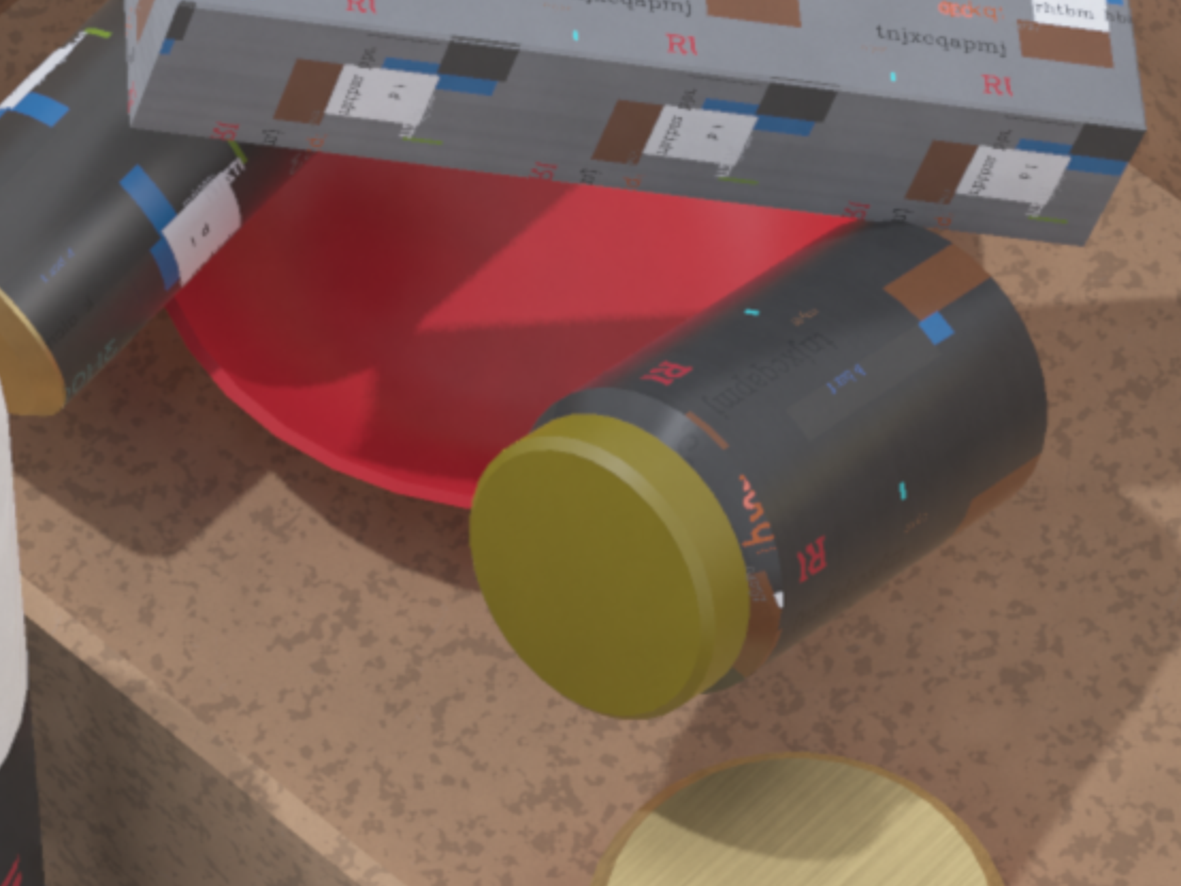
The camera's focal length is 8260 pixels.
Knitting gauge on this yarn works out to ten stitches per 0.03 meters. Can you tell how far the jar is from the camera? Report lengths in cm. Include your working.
Actual size ≈ 12.4 cm
Edges: (502, 633), (1016, 310)
Size in pixels = sqrt((1016 - 502)^2 + (633 - 310)^2) = 607 px
Distance from the camera = focal length * actual size / size in pixels = 8260 * 12.4 / 607 = 168.7 cm
